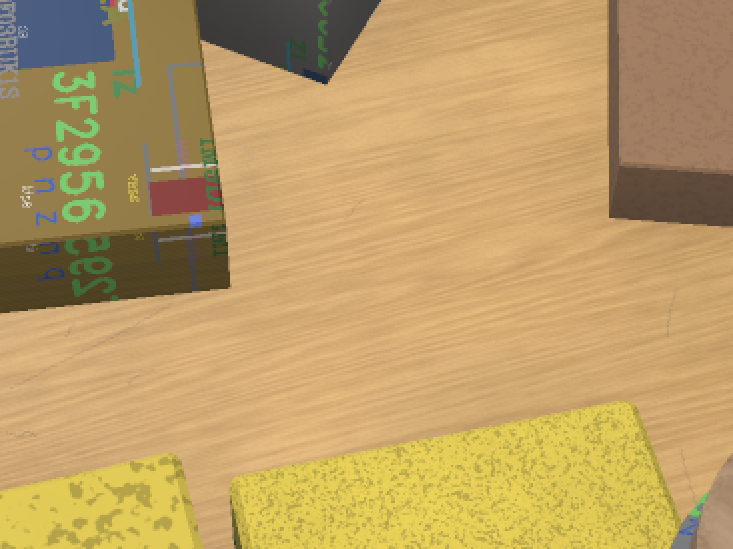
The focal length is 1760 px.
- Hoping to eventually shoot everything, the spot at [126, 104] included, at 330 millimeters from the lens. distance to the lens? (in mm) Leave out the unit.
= 450
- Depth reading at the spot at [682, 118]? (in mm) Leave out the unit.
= 459
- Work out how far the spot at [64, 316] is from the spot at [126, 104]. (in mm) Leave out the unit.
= 56
